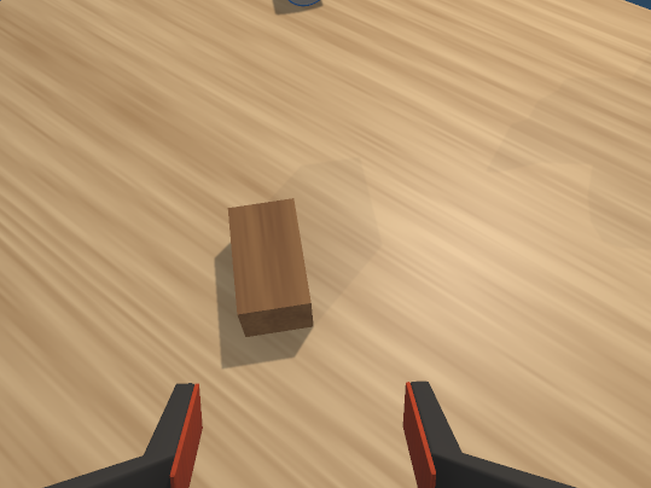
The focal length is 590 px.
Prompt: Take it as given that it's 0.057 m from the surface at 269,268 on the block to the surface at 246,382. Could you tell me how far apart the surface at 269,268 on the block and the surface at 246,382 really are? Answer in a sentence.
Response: No need to estimate: it's 0.057 m.

